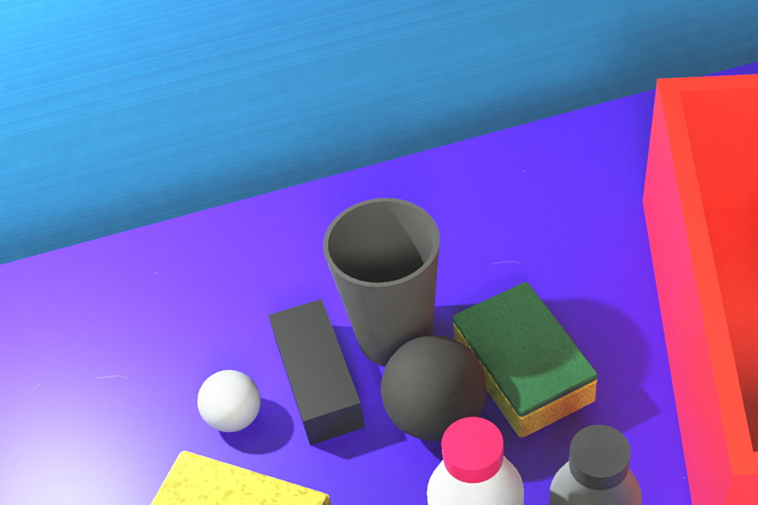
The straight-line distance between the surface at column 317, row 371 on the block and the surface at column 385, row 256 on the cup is 9cm.
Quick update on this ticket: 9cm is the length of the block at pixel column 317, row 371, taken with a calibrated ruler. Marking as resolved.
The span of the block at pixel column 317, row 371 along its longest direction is 9cm.
